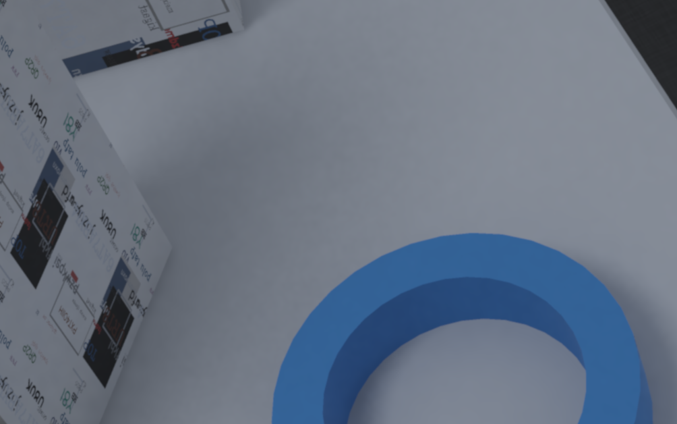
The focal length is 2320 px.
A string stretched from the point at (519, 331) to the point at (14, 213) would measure 154 mm.
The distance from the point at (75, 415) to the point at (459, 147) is 147 mm.
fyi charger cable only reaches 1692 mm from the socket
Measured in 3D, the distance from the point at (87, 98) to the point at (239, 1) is 61 mm.
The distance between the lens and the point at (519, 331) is 685 mm.
